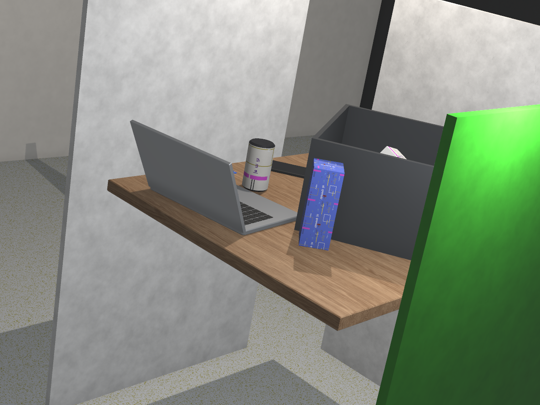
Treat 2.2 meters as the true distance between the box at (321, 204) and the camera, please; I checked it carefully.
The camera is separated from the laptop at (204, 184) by 2.22 meters.
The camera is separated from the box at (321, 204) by 2.2 meters.
